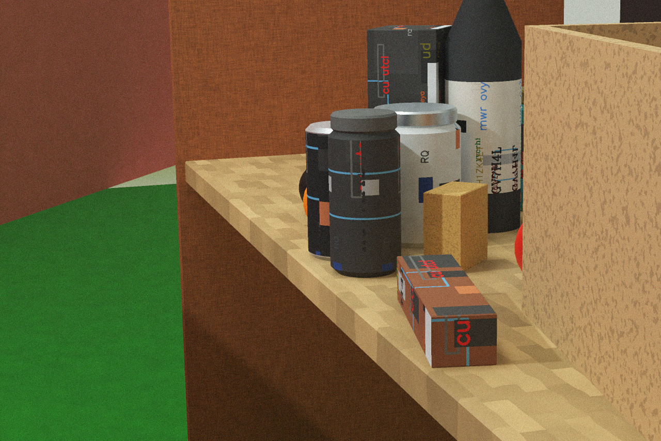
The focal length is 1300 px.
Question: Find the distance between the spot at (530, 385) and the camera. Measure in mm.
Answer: 837 millimeters

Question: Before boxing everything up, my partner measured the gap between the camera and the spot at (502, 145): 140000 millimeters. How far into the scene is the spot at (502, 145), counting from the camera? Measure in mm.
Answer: Roughly 1273 millimeters. The 140000 millimeters figure must have the wrong number or unit.

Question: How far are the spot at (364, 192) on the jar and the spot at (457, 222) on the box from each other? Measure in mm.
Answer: 87 millimeters

